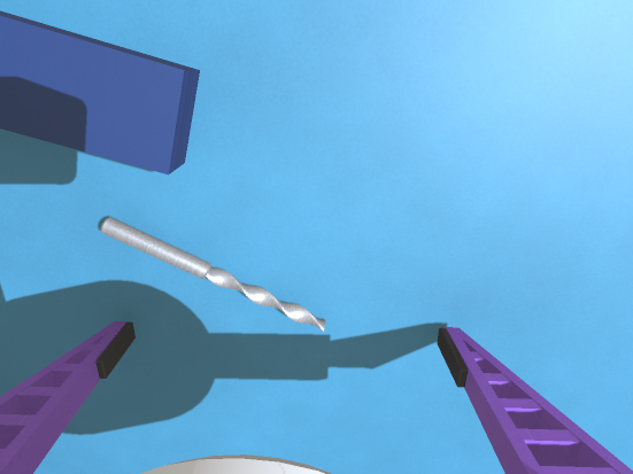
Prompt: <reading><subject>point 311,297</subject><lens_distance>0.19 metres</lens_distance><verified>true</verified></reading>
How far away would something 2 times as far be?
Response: 0.38 metres

